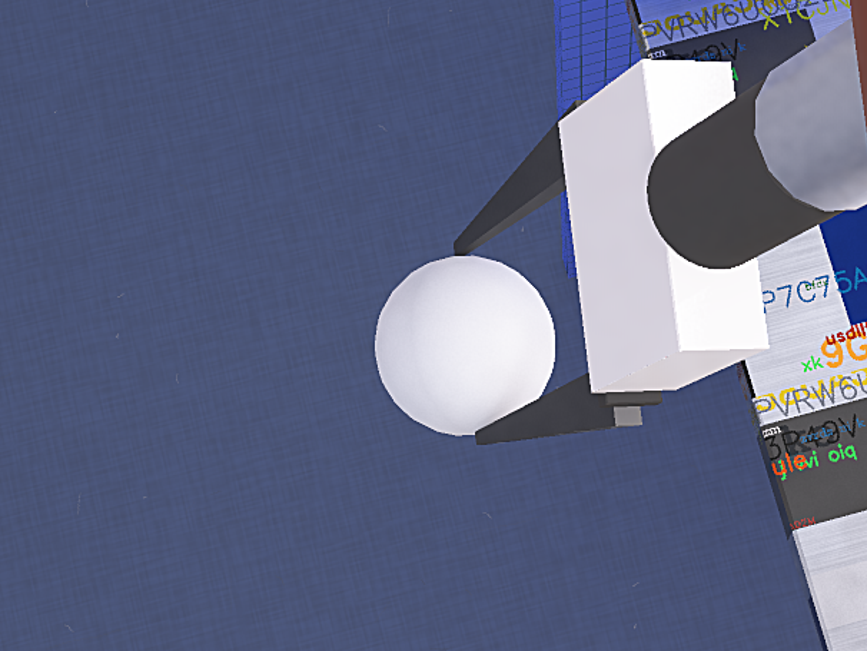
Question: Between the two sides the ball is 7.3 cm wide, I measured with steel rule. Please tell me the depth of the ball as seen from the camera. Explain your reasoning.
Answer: Physical size = 7.3 cm, as given
Endpoints: (384, 386), (541, 297)
Apparent size = √((541 − 384)² + (386 − 297)²) = 180 px
Focal length ≈ 2260 px
Depth = focal length × physical size / apparent size = 2260 × 7.3 / 180 = 91.7 cm
